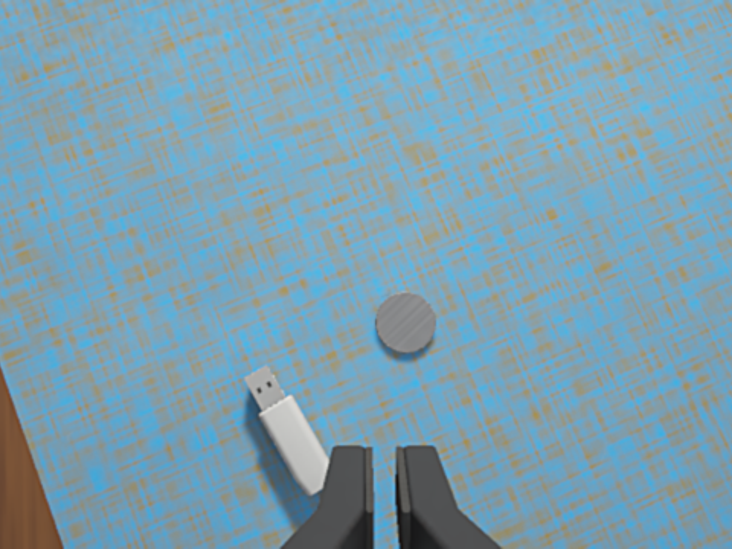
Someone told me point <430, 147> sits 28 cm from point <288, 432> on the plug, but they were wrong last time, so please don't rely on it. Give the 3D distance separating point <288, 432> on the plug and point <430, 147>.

about 11 cm

